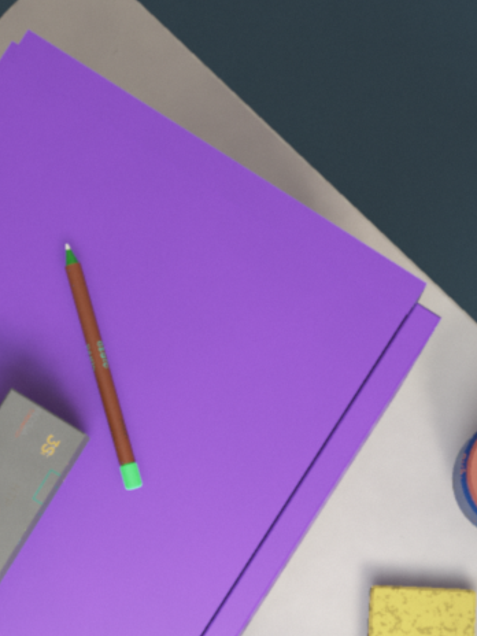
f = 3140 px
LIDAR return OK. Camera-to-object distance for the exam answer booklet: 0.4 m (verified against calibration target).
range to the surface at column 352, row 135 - 2.9 m.
